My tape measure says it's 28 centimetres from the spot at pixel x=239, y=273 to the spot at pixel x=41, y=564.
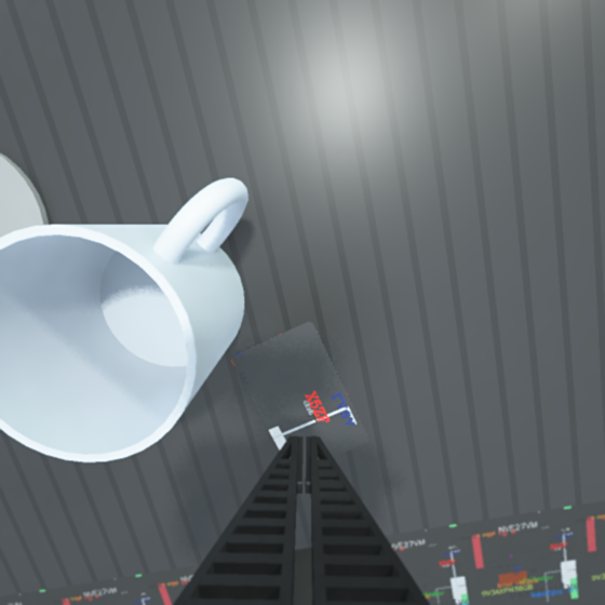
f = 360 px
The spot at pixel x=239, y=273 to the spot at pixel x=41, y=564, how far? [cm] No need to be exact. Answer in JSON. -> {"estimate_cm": 28}
